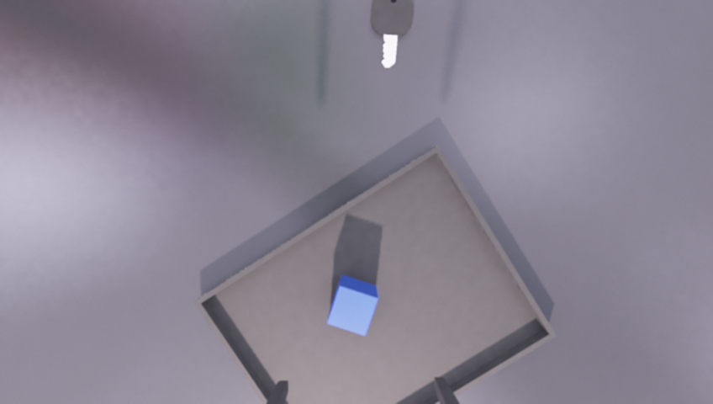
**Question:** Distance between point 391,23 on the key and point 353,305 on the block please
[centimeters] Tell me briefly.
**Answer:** About 17.8cm, straight-line.

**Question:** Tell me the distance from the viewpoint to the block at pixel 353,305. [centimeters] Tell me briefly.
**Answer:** Roughly 21cm.

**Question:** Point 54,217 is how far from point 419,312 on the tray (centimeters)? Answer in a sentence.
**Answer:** I'd say 25.5cm.

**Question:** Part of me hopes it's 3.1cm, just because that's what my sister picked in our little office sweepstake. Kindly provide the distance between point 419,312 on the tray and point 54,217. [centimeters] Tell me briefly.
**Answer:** Approximately 25.5cm.

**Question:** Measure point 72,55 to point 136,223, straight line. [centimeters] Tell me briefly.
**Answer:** approx 11.6cm

